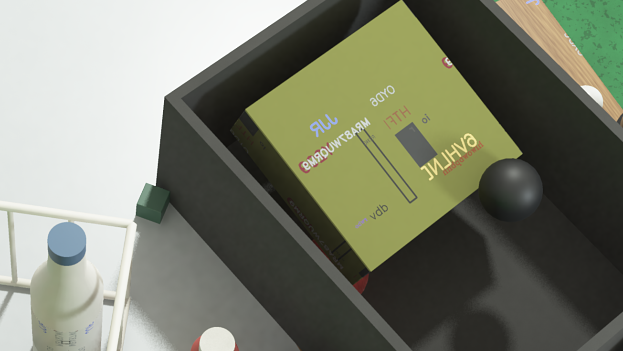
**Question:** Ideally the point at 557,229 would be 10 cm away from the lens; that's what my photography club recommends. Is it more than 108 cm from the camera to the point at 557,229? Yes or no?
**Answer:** Yes

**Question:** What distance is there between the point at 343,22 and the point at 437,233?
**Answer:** It comes to 22 cm.

